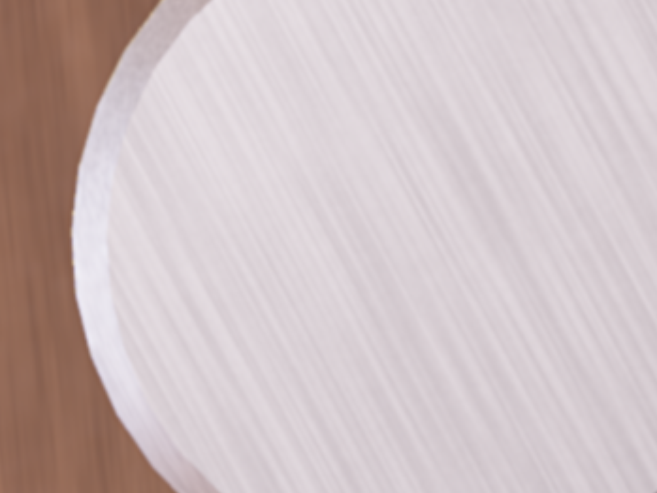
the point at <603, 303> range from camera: 333 mm
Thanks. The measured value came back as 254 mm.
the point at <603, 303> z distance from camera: 254 mm
